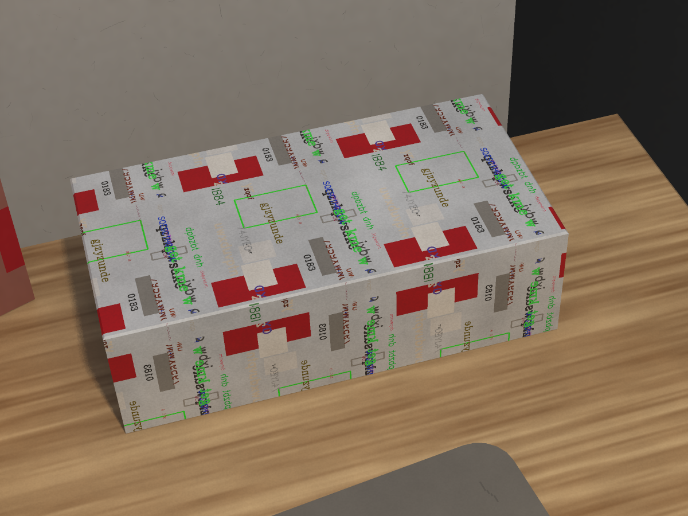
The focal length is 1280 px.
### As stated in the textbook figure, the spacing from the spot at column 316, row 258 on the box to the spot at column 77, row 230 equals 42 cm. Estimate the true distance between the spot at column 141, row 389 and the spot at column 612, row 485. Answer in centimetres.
22.8 cm

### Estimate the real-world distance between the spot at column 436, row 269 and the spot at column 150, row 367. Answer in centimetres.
14.4 cm

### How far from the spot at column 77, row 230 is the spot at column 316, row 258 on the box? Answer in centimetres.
Straight line: 42 cm.

